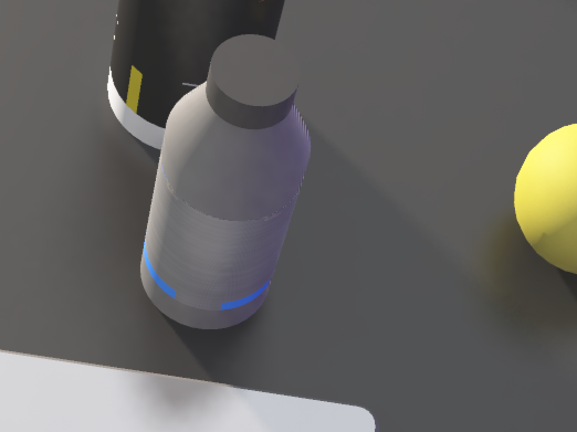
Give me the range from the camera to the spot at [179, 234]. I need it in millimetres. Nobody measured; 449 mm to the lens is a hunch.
It's 610 mm away.
